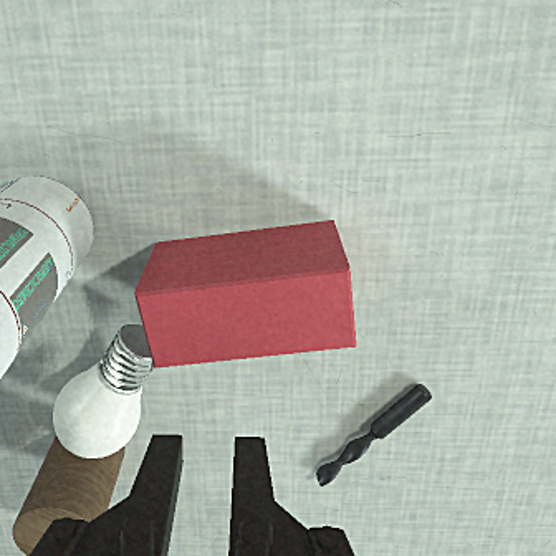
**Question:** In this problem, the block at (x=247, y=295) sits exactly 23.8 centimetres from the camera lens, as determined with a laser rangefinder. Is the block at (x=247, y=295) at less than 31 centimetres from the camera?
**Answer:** yes

